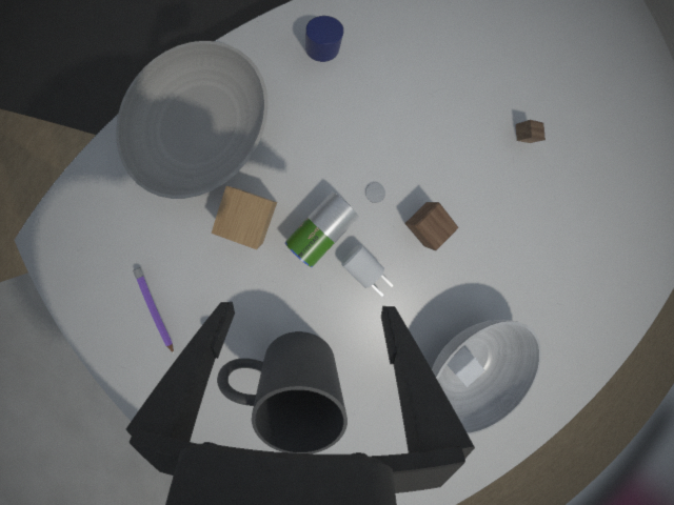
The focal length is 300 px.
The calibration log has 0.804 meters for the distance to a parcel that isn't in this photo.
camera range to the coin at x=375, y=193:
0.275 meters
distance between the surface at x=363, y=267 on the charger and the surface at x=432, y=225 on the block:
0.072 meters
